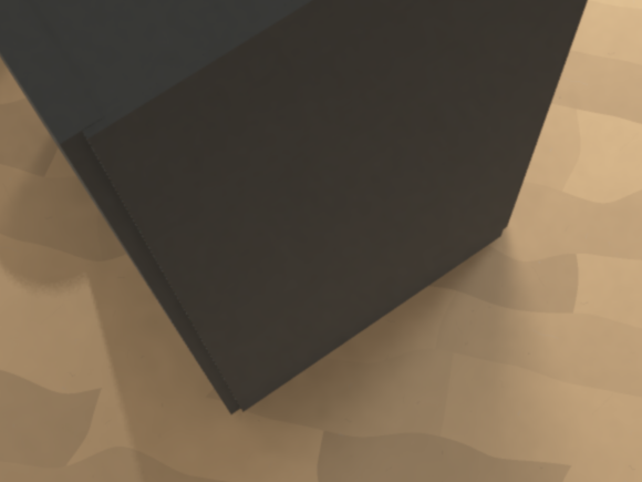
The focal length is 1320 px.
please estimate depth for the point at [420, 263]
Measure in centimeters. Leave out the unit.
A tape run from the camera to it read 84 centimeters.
84
